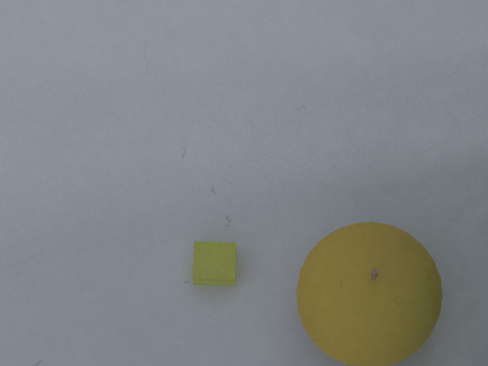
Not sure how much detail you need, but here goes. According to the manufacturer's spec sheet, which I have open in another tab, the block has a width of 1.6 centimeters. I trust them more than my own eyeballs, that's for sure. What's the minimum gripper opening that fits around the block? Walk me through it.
Physical size = 1.6 cm, as given
So the width is 1.6 cm.
